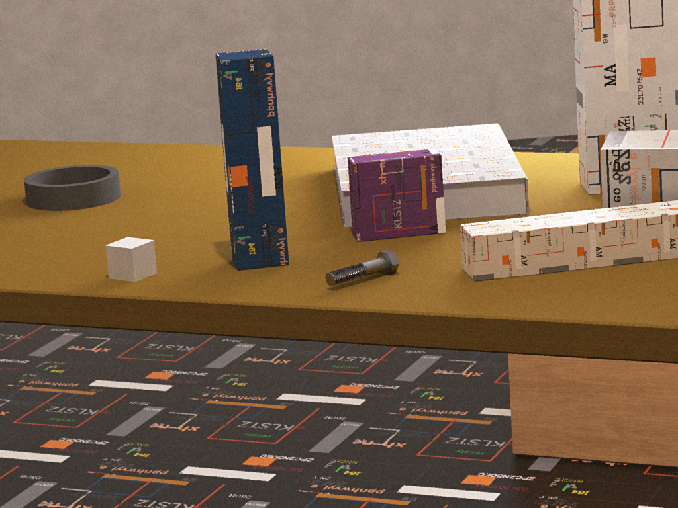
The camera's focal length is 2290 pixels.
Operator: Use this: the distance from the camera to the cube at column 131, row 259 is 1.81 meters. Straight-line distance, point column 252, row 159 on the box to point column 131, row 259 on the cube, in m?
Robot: 0.12 meters
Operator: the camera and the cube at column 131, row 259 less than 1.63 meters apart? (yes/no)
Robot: No
